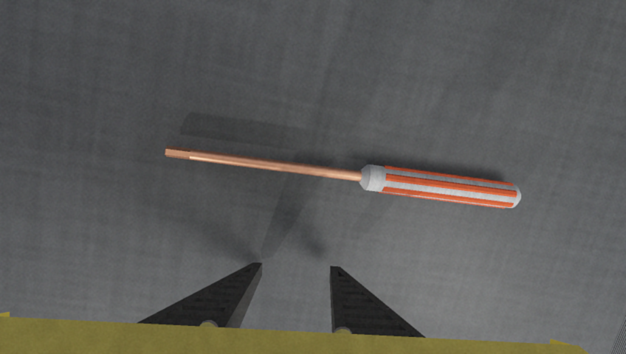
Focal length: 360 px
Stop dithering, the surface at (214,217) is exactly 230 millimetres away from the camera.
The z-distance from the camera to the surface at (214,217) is 230 millimetres.
